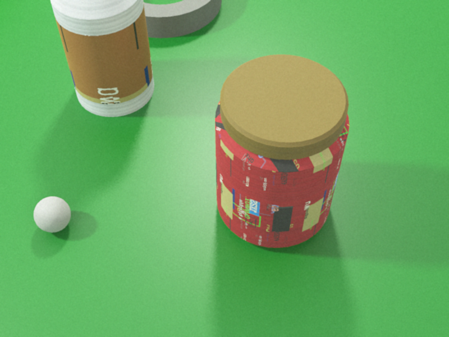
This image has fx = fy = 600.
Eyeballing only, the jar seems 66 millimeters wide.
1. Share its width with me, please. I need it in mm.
78 millimeters
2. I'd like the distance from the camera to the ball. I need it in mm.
412 millimeters
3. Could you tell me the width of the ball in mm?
24 millimeters
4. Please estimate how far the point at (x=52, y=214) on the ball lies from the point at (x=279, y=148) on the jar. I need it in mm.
172 millimeters
